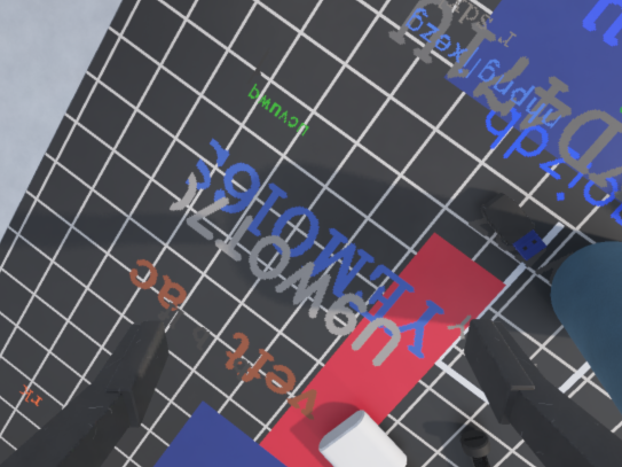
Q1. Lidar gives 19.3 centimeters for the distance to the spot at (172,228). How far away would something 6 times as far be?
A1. 115.8 centimeters

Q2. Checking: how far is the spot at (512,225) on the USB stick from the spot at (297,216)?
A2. 8.7 centimeters

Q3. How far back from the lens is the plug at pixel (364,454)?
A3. 18.7 centimeters

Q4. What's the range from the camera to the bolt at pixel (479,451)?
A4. 17.6 centimeters

